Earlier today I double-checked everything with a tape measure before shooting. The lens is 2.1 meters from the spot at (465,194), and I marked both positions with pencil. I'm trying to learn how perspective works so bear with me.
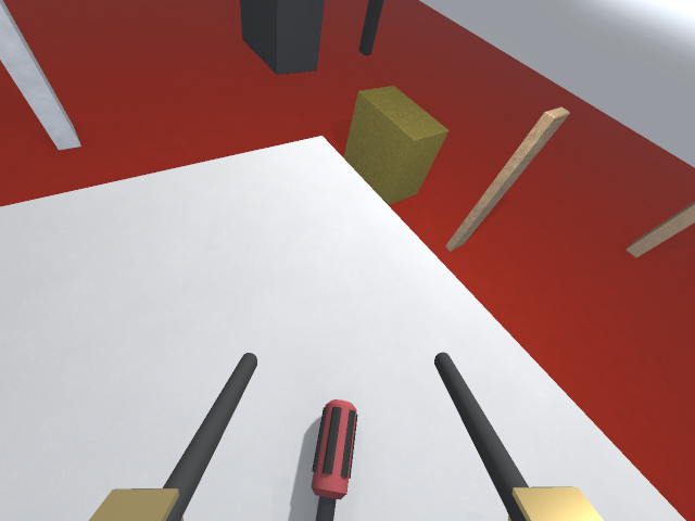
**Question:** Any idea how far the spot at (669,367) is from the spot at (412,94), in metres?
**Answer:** 2.662

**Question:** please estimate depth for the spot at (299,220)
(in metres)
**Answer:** 0.326

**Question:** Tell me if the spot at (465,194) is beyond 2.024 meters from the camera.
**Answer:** Yes

